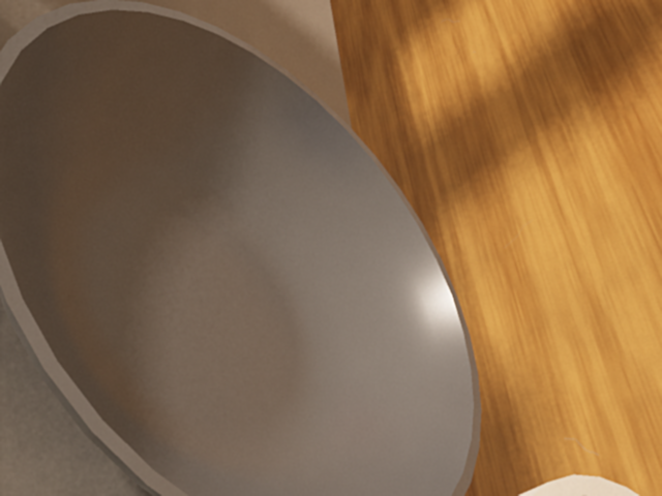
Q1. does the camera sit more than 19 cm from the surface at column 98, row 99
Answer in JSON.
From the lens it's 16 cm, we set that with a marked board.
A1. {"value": false}

